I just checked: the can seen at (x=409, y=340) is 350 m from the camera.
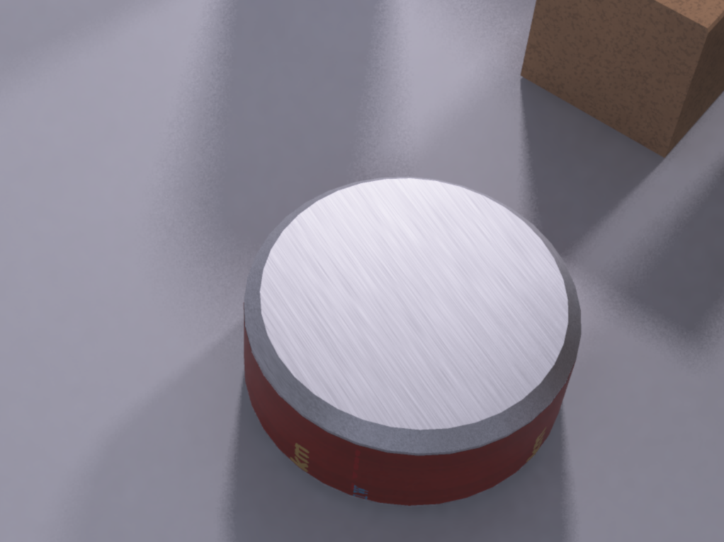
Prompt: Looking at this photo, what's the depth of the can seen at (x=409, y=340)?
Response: I think there's been a mix-up: it looks like 351 mm, not 350 m.

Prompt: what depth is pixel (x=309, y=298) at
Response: Approximately 357 mm.

